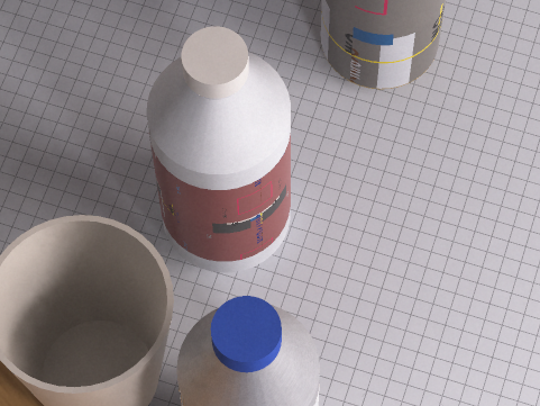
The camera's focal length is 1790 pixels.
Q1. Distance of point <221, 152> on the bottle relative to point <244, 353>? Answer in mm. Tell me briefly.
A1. About 116 millimeters.

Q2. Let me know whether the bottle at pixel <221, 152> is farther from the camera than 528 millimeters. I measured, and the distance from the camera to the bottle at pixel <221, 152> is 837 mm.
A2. Yep

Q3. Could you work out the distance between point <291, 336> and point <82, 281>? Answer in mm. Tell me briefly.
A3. Straight line: 150 millimeters.

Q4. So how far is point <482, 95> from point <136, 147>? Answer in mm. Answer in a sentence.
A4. It comes to 195 millimeters.

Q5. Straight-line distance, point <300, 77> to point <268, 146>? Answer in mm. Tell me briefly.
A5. 163 millimeters

